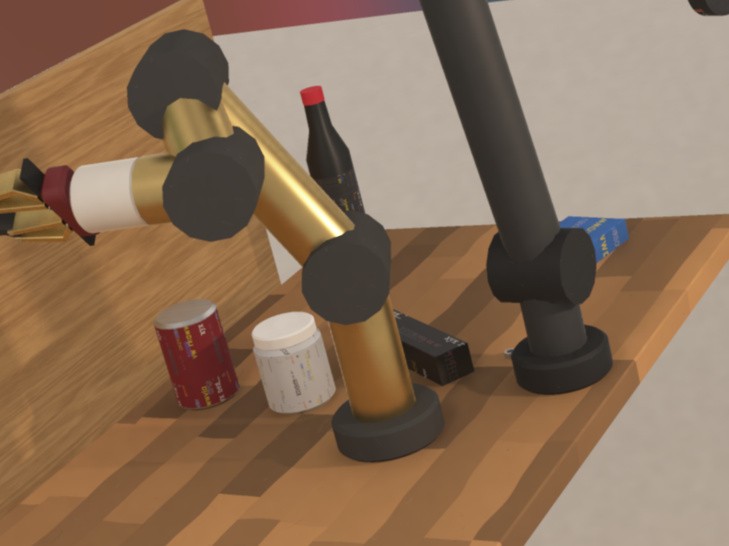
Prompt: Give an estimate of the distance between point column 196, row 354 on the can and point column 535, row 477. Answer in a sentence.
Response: I get 0.47 m.

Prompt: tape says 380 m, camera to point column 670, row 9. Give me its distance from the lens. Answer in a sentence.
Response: 380 m can't be right. It looks like about 6.16 m.

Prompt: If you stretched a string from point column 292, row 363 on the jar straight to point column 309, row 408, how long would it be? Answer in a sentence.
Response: It comes to 0.06 m.

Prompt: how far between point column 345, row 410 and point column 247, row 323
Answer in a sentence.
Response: I get 0.42 m.

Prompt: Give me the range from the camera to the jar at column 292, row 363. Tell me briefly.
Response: Estimated at 1.81 m.

